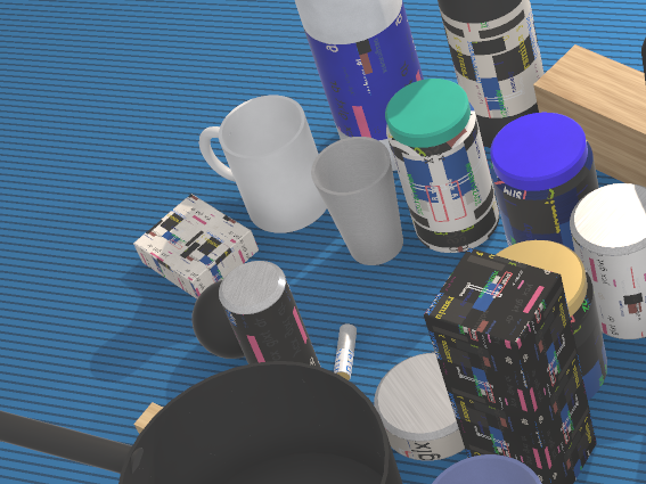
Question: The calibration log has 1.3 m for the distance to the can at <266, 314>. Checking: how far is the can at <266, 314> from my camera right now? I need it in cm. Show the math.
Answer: Distance from the camera ≈ 130.0 cm (from the question)
So the depth is 130.0 cm.
